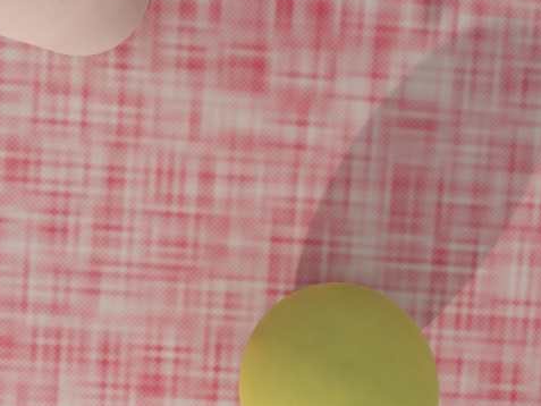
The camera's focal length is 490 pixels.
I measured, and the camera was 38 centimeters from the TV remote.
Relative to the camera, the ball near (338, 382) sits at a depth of 13.5 centimeters.
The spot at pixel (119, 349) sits 20 centimeters from the camera.
